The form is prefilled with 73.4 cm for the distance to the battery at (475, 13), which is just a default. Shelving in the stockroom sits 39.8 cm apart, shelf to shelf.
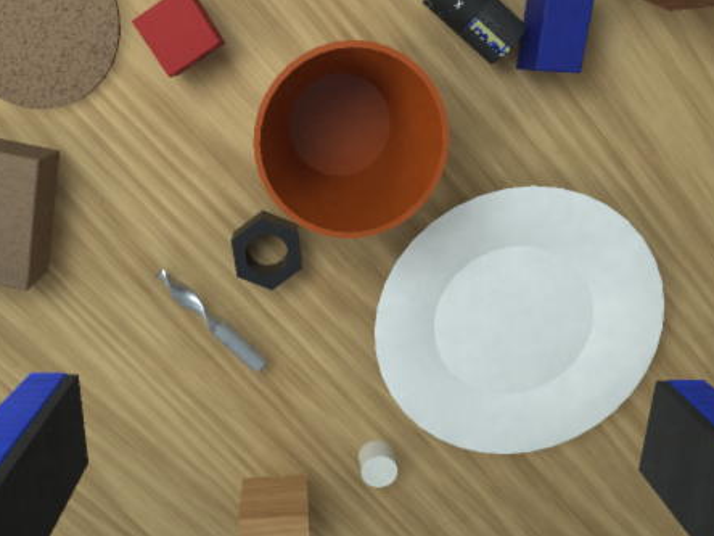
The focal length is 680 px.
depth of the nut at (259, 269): 40.2 cm
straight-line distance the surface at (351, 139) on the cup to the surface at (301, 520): 23.6 cm
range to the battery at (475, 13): 35.7 cm
